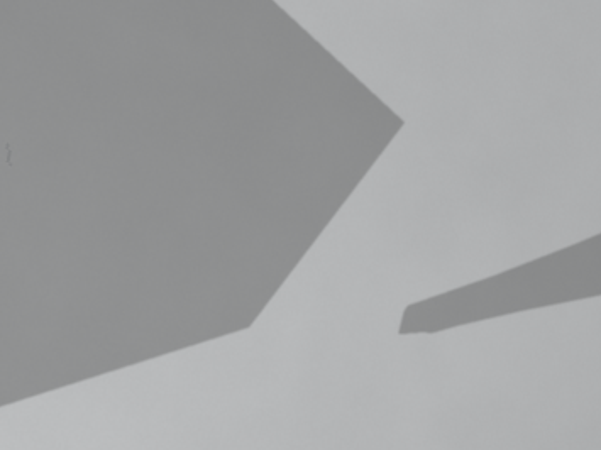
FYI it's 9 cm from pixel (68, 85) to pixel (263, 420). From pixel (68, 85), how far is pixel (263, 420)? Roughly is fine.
9 cm
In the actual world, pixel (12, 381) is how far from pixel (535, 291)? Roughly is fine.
roughly 14 cm
